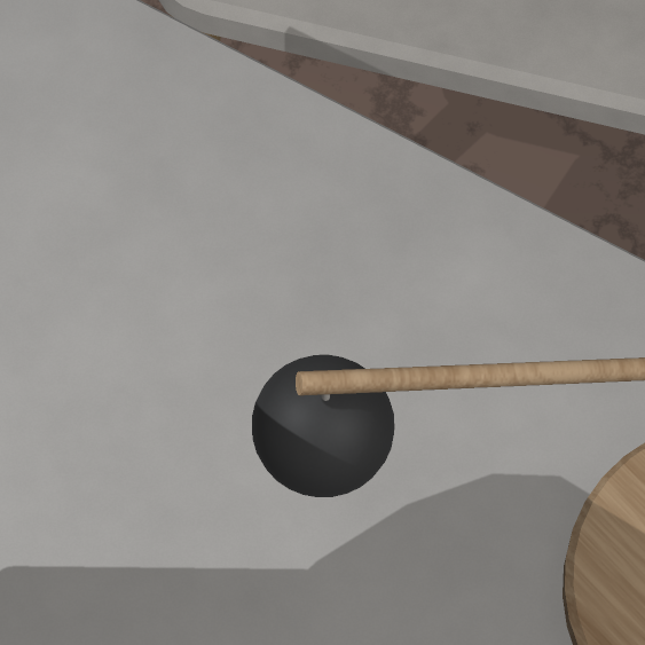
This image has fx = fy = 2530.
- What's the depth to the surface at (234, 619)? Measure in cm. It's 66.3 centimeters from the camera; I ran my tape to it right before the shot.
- 66.3 centimeters
